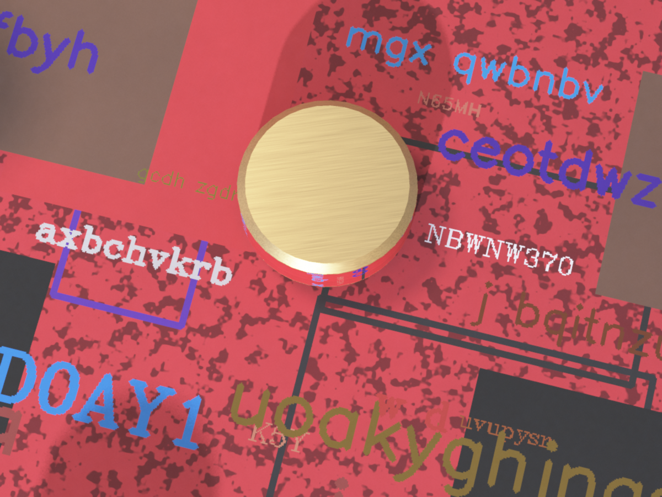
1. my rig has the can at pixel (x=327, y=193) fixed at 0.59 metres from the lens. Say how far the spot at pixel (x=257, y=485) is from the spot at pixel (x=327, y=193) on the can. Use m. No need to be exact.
0.11 metres
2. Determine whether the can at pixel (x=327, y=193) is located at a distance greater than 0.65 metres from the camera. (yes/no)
no
